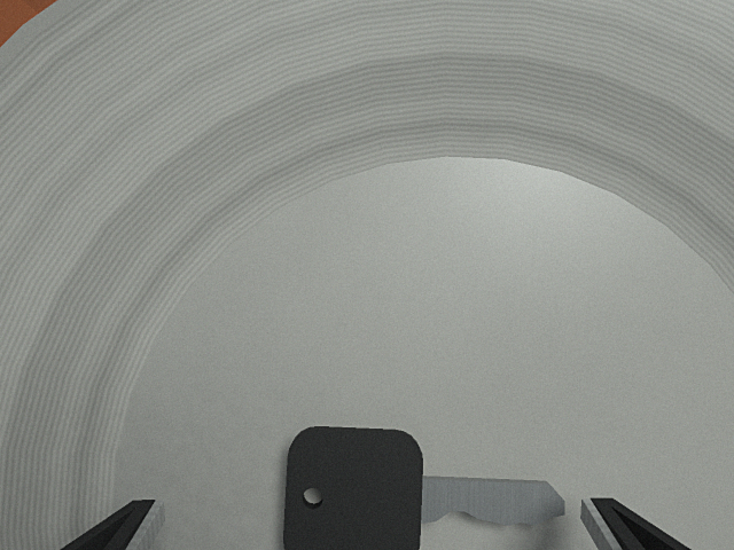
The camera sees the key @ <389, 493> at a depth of 4.7 in.
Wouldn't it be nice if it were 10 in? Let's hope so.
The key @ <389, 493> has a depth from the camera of 4.7 in.
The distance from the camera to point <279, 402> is 4.9 in.
